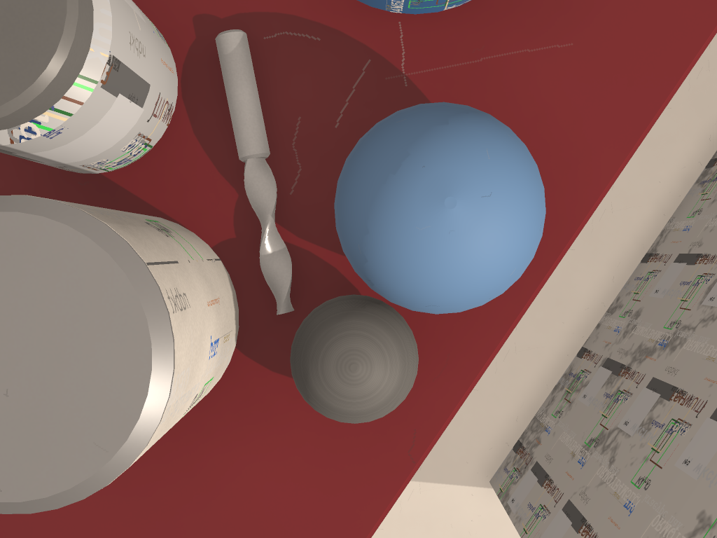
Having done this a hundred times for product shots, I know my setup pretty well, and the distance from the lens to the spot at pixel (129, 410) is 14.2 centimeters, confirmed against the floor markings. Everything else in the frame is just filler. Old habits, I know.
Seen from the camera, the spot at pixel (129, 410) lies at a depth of 14.2 centimeters.
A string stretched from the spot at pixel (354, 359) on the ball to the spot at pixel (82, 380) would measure 7 centimeters.
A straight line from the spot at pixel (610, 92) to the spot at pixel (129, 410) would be 15.6 centimeters long.
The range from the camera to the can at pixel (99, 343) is 14.2 centimeters.
